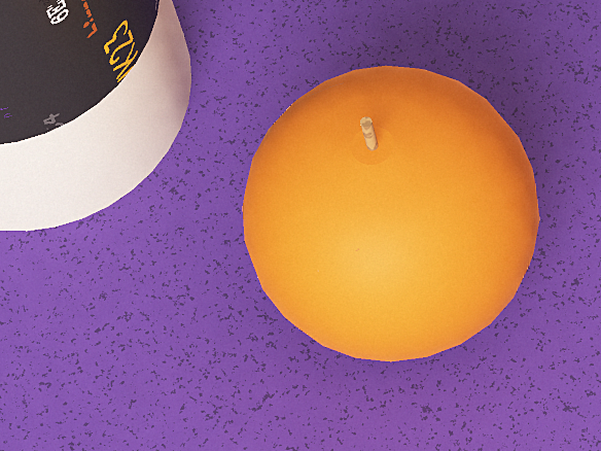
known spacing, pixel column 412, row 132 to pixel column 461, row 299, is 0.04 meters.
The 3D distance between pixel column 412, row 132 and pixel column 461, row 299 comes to 0.04 meters.
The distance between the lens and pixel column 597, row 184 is 0.87 meters.
